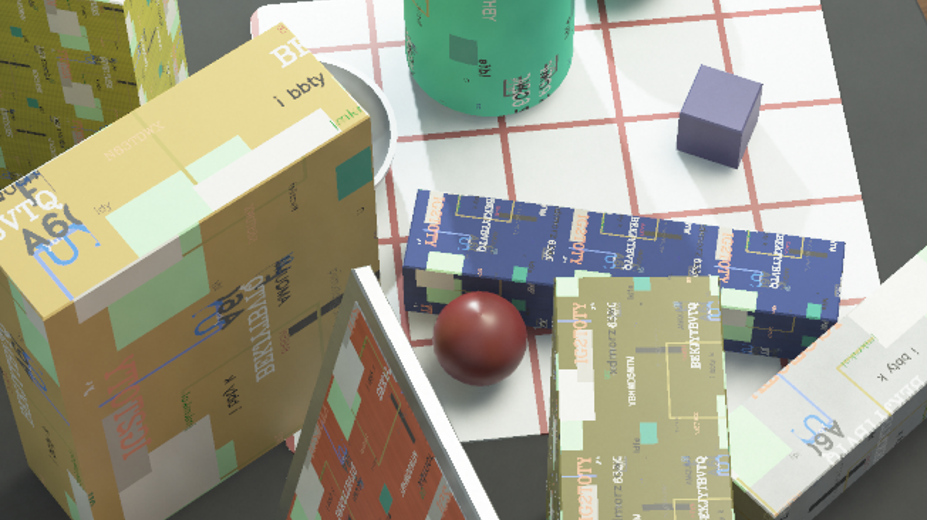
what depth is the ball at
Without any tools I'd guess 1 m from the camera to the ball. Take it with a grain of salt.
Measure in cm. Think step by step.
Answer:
Actual span ≈ 4.2 cm
Edges: (432, 338), (526, 338)
Apparent span = 526 − 432 = 94 px
Focal length ≈ 2890 px
Depth = focal length × actual span ÷ apparent span = 2890 × 4.2 ÷ 94 = 129.1 cm
